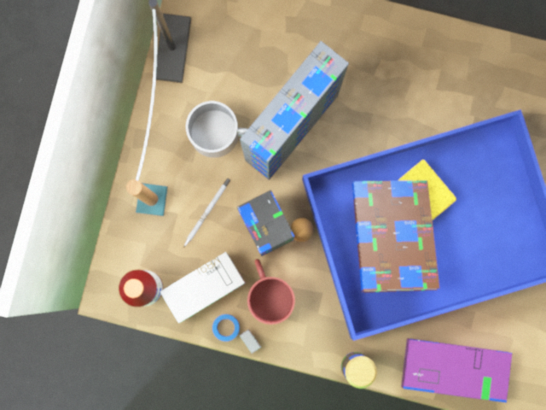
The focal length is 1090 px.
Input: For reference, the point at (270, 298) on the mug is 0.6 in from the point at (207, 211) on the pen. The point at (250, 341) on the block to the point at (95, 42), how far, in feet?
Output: 1.9 feet
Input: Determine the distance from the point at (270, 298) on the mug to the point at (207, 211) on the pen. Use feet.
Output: Roughly 0.6 feet. The 0.6 in figure must have the wrong number or unit.
